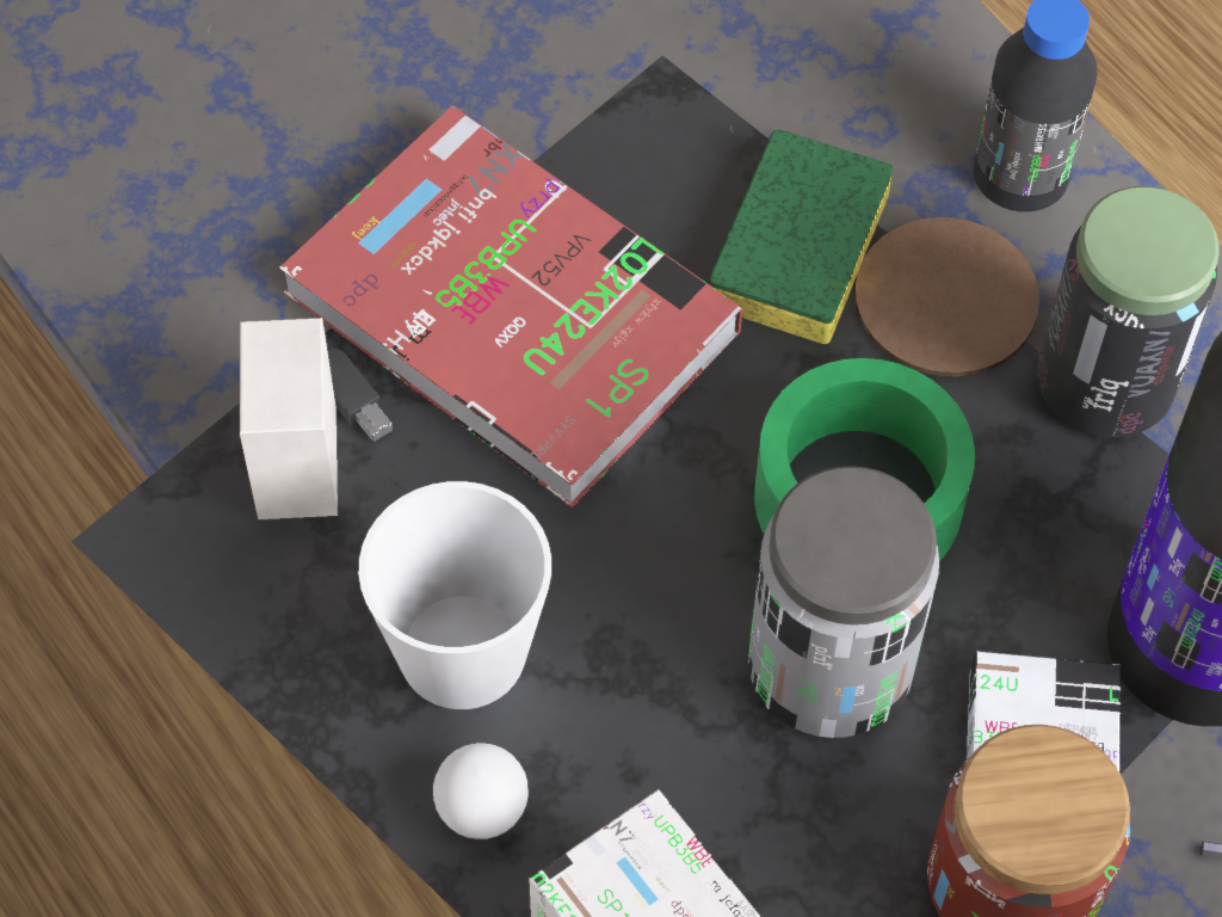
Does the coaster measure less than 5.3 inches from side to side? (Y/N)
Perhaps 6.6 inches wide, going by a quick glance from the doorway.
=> Y
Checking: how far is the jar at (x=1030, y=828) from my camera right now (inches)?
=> The depth of the jar at (x=1030, y=828) is 46.4 inches.
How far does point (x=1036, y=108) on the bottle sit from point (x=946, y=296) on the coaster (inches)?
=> Going straight from point (x=946, y=296) on the coaster to point (x=1036, y=108) on the bottle covers 4.2 inches.
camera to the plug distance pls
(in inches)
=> Along the camera's viewing axis, the plug is 54.1 inches out.
